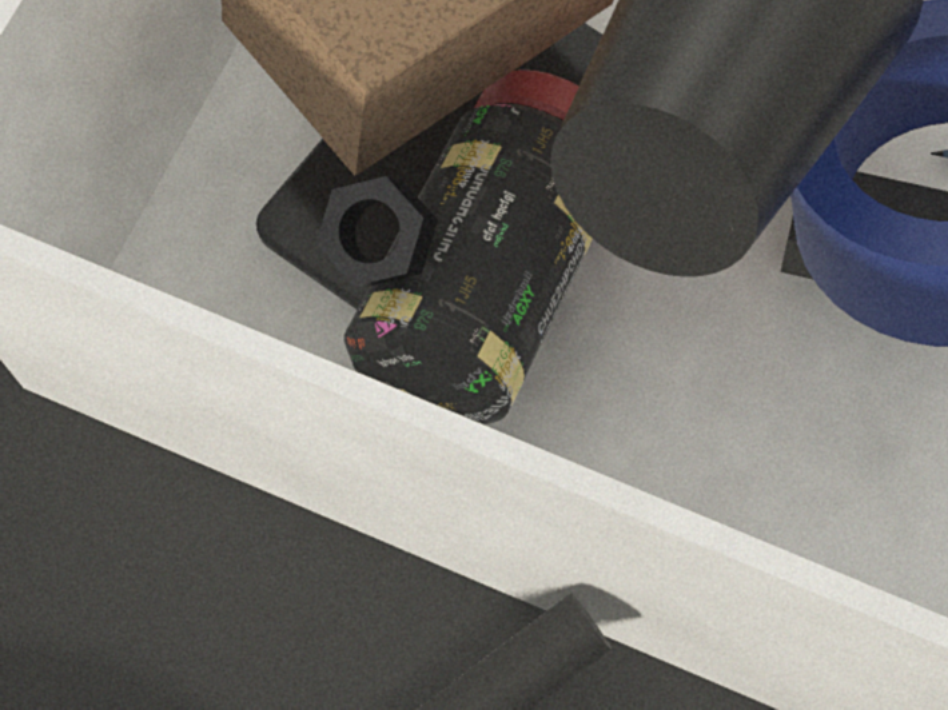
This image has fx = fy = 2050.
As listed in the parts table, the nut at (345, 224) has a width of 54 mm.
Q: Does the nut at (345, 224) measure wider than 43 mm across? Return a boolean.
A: true
